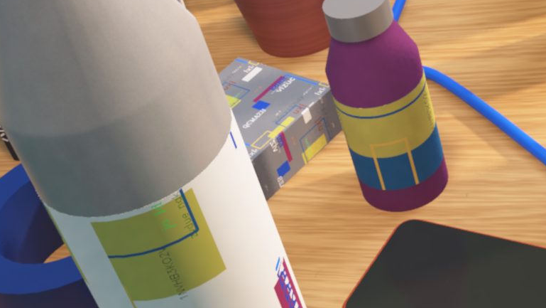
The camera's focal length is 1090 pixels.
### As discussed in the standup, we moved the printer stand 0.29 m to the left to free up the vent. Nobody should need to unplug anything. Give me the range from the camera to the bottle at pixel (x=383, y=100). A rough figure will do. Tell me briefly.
I'd estimate 0.51 m.

